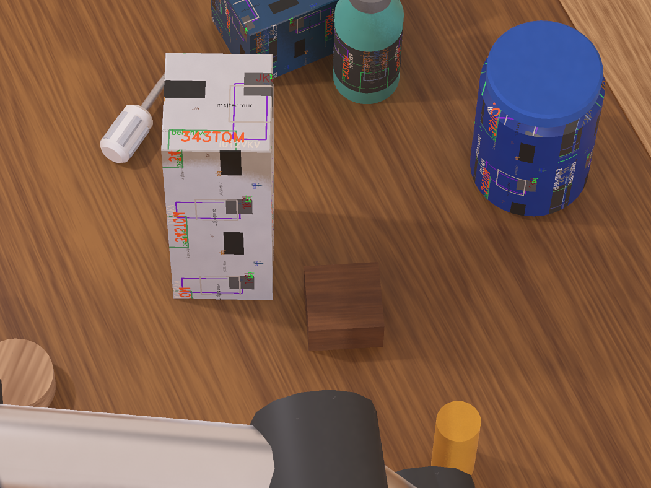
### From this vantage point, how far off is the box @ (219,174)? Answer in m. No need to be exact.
Looks like 1.6m.

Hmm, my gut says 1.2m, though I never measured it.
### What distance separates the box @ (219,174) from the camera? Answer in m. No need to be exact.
Close to 1.6m.

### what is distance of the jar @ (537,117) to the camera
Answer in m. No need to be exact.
Estimated at 1.7m.

